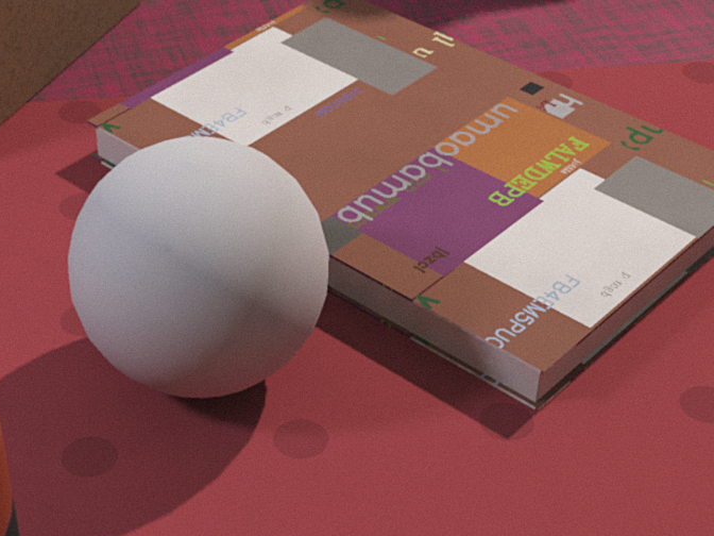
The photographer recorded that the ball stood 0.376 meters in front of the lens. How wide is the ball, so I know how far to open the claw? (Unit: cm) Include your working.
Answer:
Depth = 37.6 cm (your figure)
Edges: (68, 266), (327, 266)
Span in the image = 327 − 68 = 259 px
Focal length ≈ 1510 px
Physical span = depth × span in the image ÷ focal length = 37.6 × 259 ÷ 1510 = 6.4 cm
